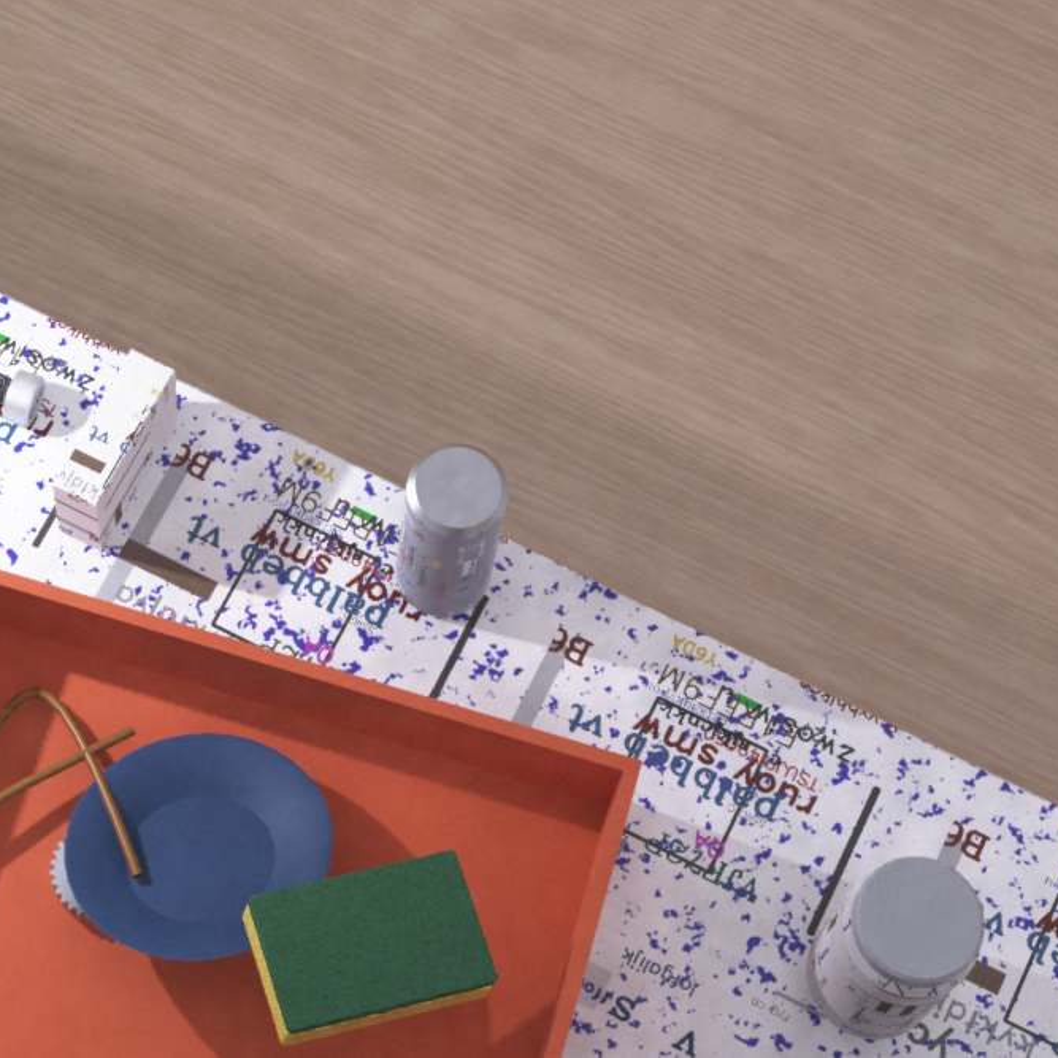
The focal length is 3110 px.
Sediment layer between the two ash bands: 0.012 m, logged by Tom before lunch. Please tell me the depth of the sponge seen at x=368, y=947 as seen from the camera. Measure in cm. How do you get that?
Actual size ~ 11.6 cm
Endpoints: (261, 972), (478, 919)
Apparent size = sqrt((478 - 261)**2 + (972 - 919)**2) = 223 px
Depth = focal length * actual size / apparent size = 3110 * 11.6 / 223 = 161.8 cm
